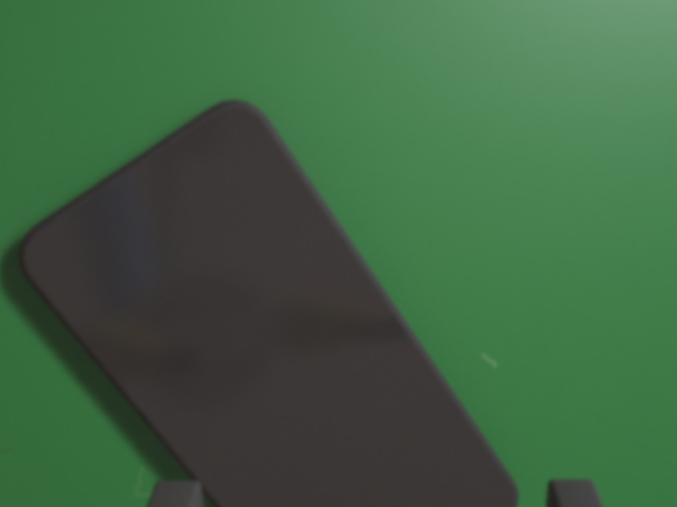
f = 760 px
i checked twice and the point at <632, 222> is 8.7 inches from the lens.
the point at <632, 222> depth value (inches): 8.7
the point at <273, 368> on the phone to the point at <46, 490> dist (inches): 2.6
